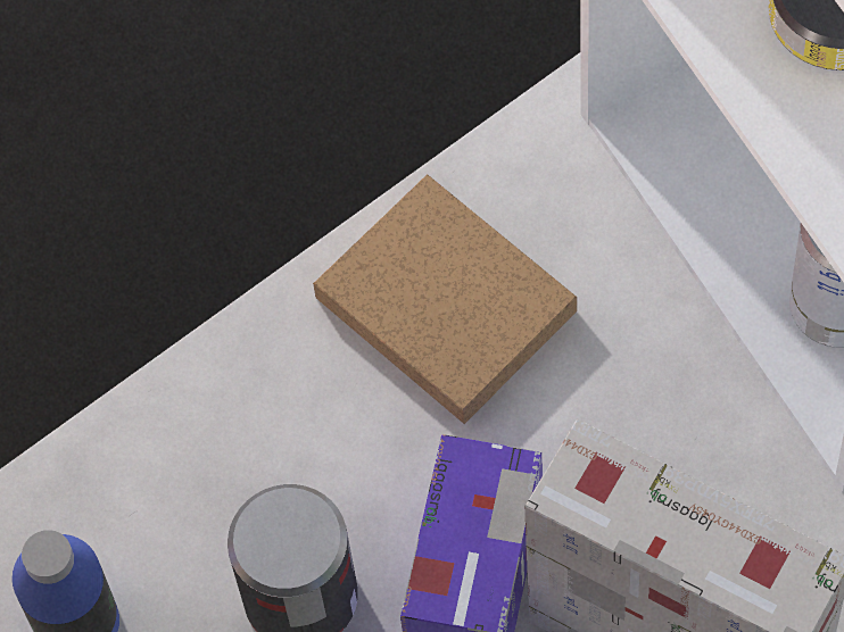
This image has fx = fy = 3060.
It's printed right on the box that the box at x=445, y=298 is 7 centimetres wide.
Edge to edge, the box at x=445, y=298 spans 7 centimetres.
